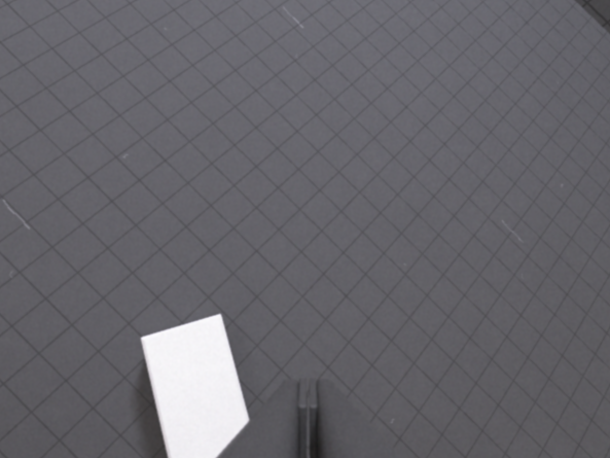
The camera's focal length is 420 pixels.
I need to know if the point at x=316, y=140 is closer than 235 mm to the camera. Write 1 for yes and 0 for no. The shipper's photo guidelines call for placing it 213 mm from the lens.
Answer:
0
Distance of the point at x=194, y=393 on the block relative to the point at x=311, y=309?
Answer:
I get 83 mm.
